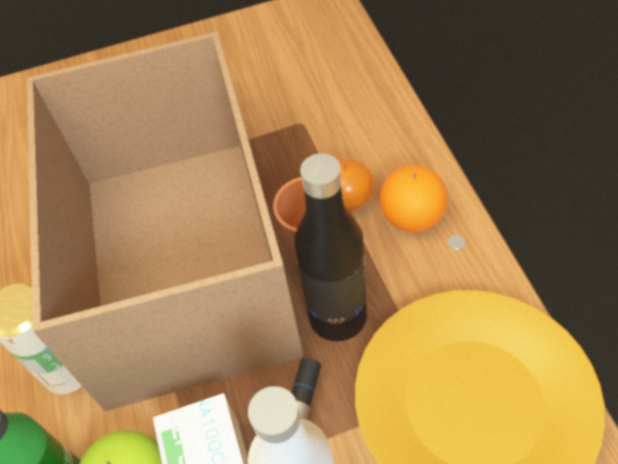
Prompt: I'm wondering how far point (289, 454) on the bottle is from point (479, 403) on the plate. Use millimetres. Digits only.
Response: 261

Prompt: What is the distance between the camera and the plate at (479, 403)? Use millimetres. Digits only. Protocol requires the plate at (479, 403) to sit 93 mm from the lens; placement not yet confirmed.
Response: 647

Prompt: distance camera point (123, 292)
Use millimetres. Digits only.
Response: 753

